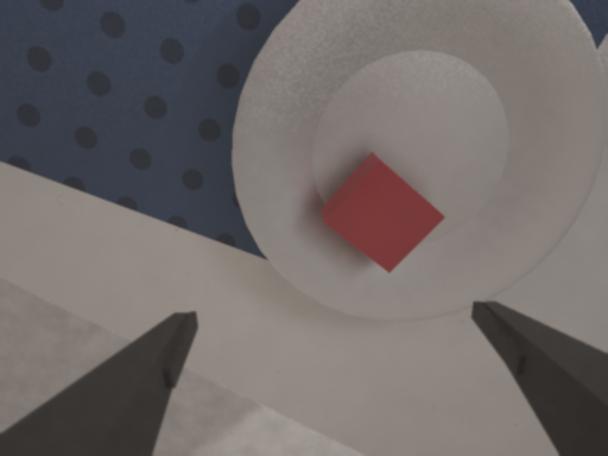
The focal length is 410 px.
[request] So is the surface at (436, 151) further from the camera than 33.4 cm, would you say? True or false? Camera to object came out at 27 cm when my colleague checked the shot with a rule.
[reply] False.
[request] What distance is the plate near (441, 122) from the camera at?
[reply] About 26.3 cm.
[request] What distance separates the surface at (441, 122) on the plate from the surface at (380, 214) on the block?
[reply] About 7.3 cm.
